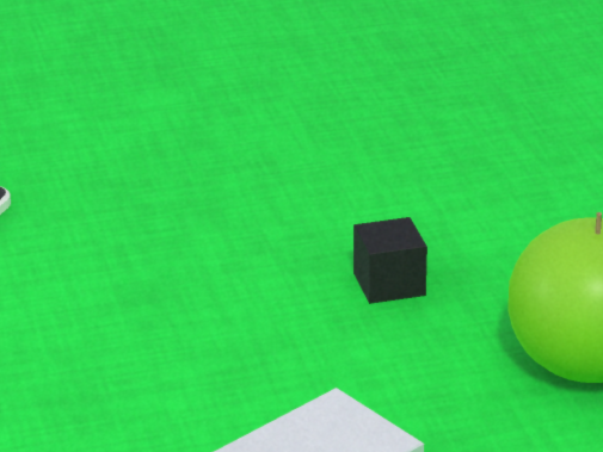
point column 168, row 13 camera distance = 136.9 cm
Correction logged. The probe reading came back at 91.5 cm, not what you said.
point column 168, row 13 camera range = 91.5 cm
